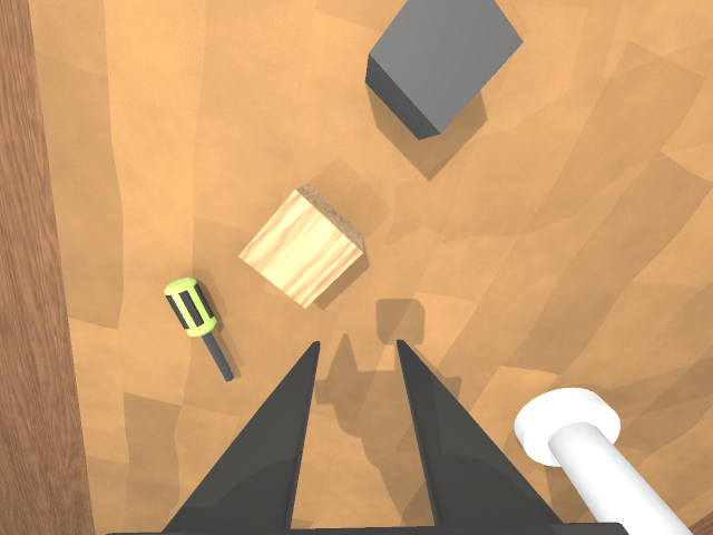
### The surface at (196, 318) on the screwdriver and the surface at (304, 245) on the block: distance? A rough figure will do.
Roughly 11 cm.

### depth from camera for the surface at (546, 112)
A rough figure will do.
16 cm or so.

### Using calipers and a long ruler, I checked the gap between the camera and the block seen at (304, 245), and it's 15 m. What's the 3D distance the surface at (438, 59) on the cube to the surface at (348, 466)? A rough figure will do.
37 cm or so.

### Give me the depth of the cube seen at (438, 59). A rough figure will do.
Its depth is about 11 cm.

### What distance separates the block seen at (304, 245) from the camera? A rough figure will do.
15 m can't be right. It looks like about 15 cm.

